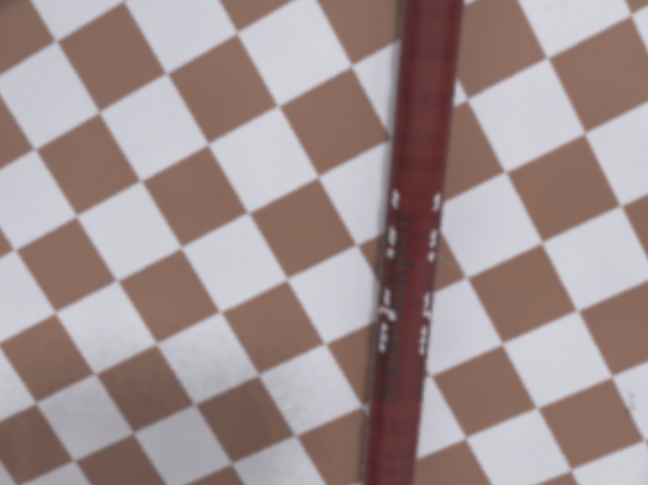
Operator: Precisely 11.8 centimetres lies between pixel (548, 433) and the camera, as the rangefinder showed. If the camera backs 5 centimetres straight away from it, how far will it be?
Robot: 16.8 centimetres.
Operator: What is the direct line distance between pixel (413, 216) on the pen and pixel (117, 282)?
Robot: About 3.5 centimetres.
